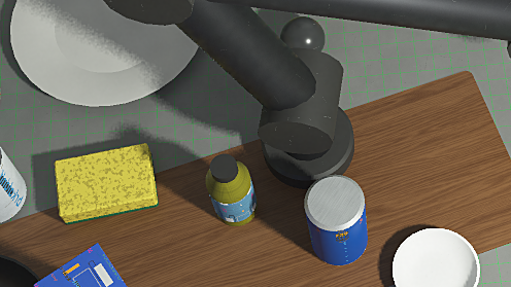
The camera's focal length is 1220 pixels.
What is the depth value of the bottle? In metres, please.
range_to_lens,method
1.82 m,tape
1.82 m
